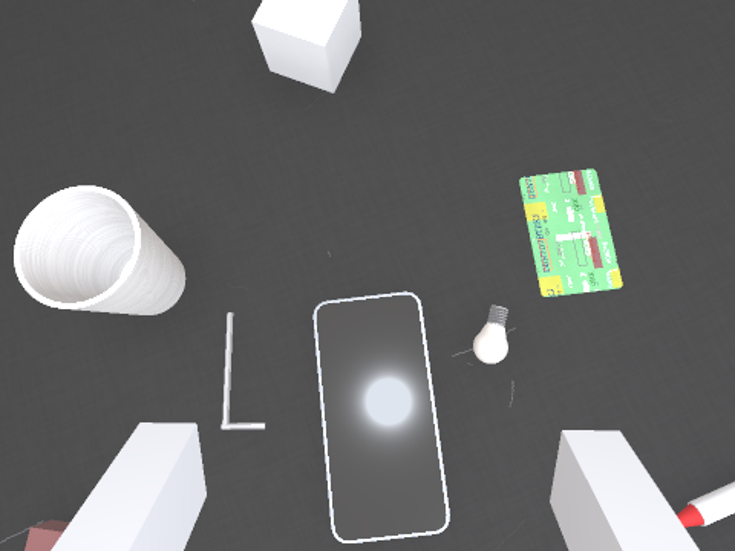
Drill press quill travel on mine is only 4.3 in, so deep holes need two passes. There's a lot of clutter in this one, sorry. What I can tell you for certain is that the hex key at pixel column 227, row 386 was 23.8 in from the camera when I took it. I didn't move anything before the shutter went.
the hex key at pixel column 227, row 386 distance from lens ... 23.8 in
